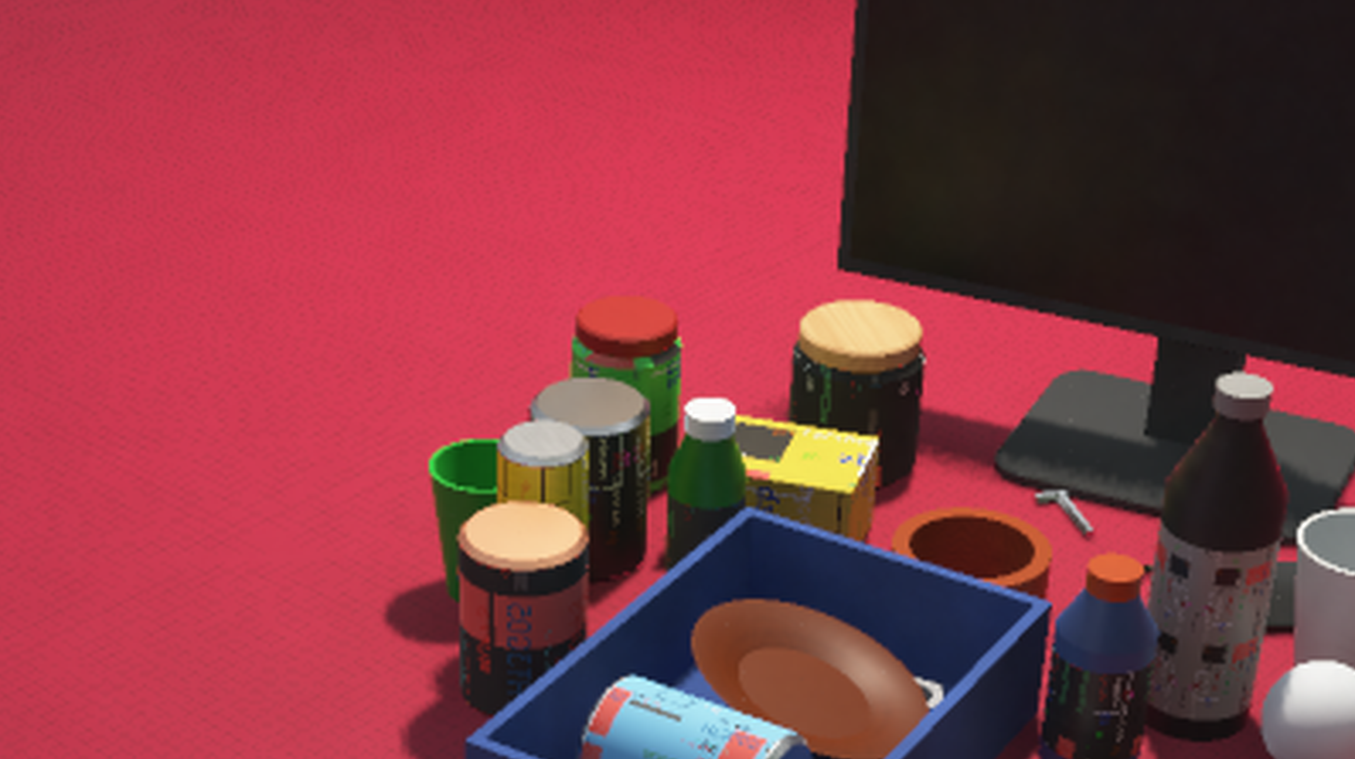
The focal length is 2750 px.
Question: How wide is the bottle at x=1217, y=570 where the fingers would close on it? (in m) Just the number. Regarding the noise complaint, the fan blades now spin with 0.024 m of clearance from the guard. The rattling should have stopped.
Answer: 0.07

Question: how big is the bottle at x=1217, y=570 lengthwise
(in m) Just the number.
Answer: 0.21

